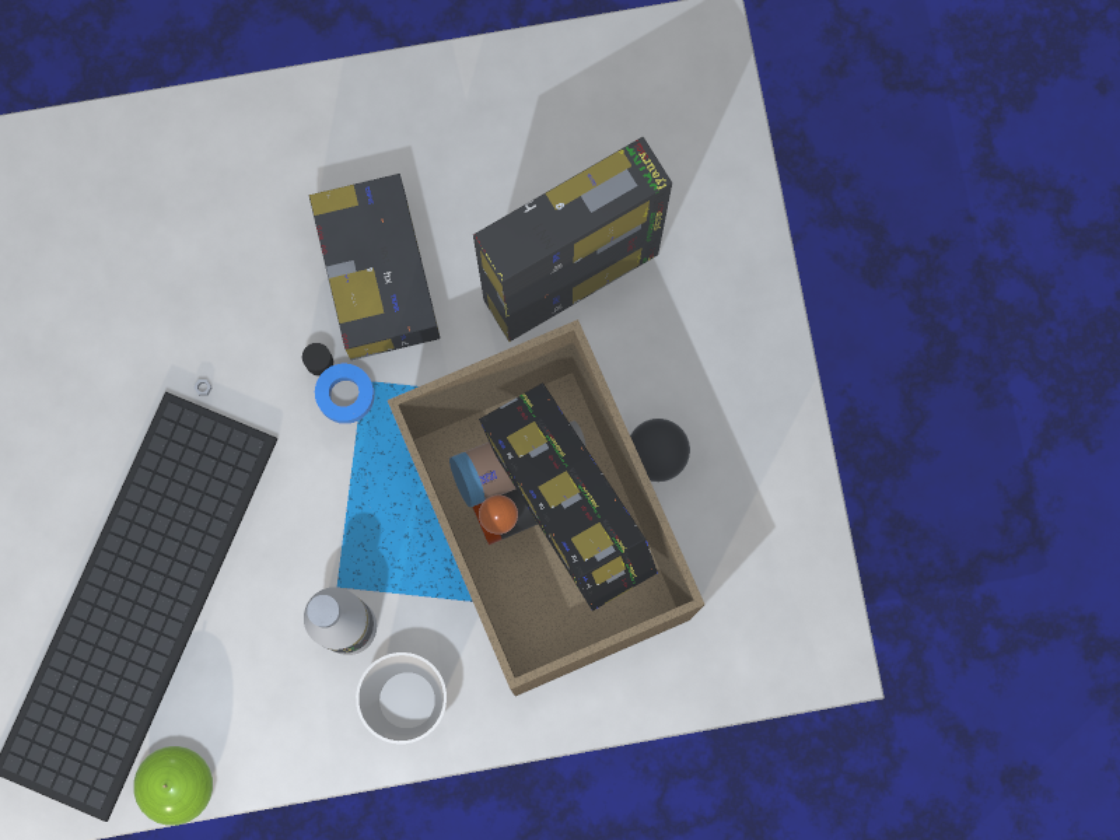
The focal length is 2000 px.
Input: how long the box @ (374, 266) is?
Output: approximately 18 cm
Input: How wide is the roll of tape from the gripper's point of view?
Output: approximately 6 cm
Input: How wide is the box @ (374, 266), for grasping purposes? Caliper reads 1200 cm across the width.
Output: I think there's been a mix-up: it looks like 10 cm, not 1200 cm.
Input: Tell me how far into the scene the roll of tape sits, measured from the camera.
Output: approximately 213 cm
